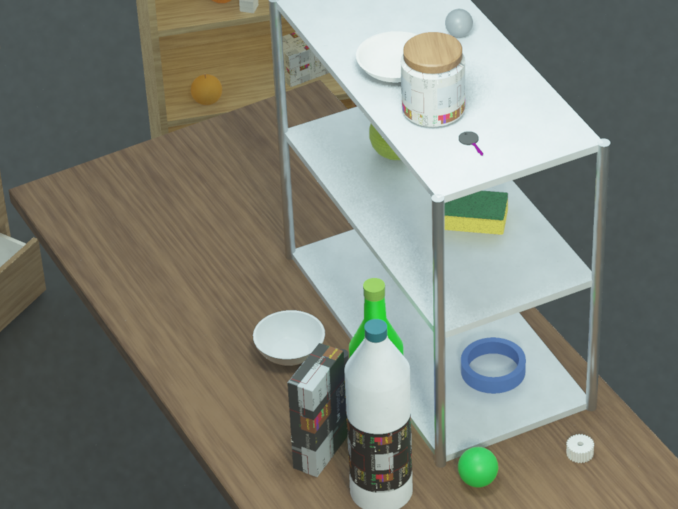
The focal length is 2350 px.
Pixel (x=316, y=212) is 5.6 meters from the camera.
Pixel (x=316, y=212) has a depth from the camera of 5.6 meters.
